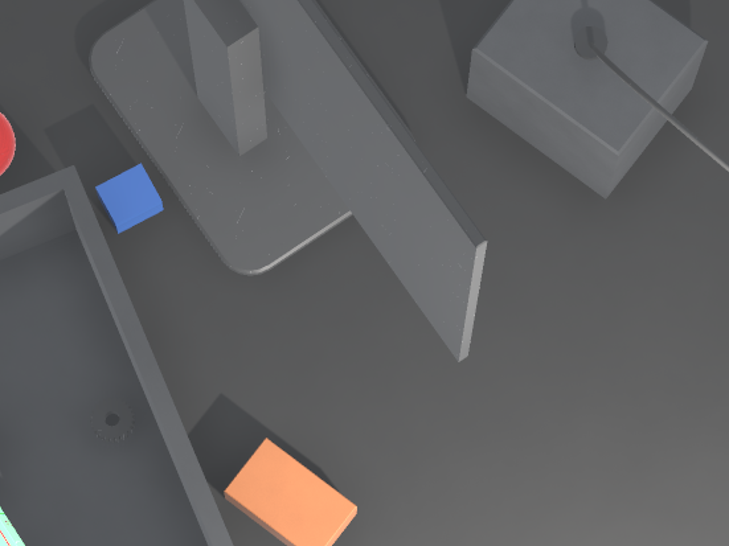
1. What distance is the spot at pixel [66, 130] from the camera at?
252 cm
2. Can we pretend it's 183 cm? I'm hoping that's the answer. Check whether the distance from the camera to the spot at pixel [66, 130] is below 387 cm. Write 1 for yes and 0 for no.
1
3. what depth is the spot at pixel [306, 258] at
250 cm
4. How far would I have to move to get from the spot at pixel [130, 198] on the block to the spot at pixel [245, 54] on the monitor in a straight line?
23 cm
